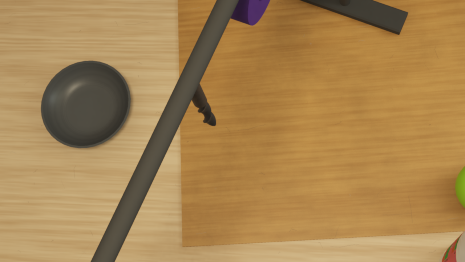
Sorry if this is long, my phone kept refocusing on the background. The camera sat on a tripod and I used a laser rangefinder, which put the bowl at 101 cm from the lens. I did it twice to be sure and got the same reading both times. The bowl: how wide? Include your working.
Depth = 101.0 cm (as stated)
Opposite edges: (49, 133), (121, 75)
Size in the image = √((121 − 49)² + (133 − 75)²) = 92 px
Focal length ≈ 790 px
True size = depth × size in the image / focal length = 101.0 × 92 / 790 = 11.8 cm
